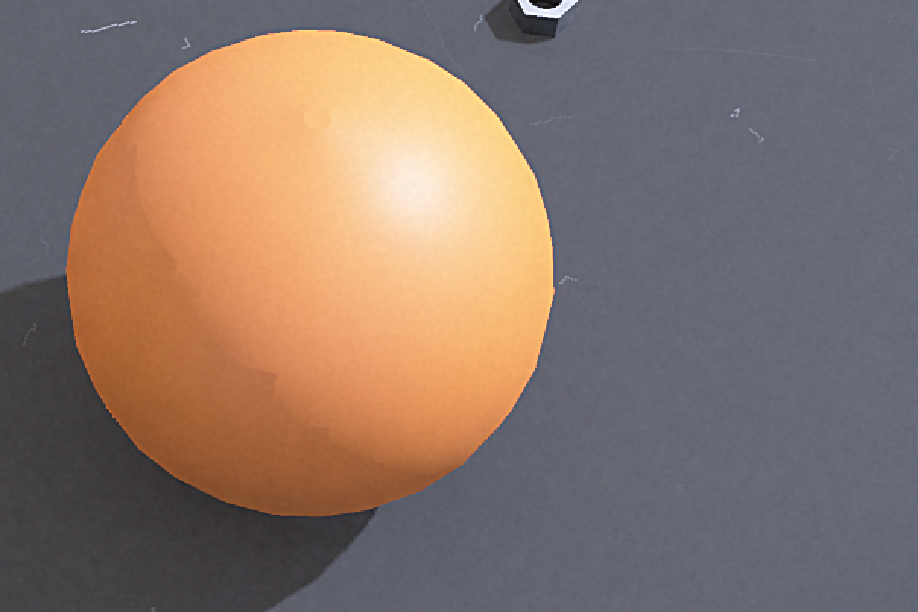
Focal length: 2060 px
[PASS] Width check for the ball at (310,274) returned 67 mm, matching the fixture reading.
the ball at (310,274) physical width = 67 mm
